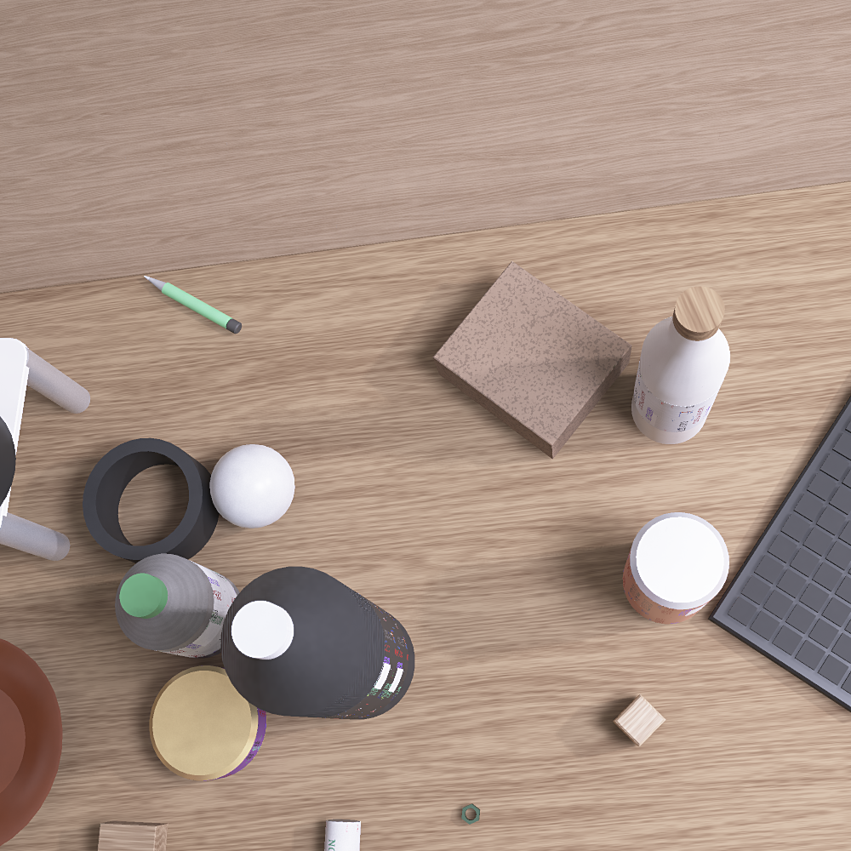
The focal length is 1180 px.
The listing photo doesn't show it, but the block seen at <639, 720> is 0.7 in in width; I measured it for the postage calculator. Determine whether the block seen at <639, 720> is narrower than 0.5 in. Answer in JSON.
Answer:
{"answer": false}
